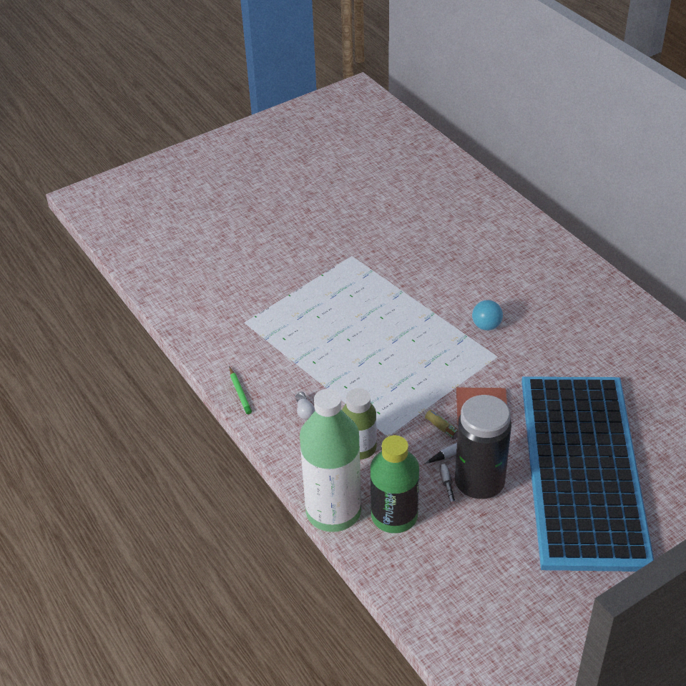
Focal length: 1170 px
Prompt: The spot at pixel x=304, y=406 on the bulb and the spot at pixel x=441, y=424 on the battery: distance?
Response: roughly 0.18 metres

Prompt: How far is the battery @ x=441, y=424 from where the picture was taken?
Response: Somewhere near 1.51 metres.

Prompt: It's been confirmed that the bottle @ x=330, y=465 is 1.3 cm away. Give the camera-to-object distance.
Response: That 1.3 cm doesn't fit this picture. I'd estimate 1.32 metres.

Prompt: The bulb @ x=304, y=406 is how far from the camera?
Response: It's roughly 1.53 metres from the lens.

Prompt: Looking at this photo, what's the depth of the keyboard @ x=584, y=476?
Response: About 1.44 metres.

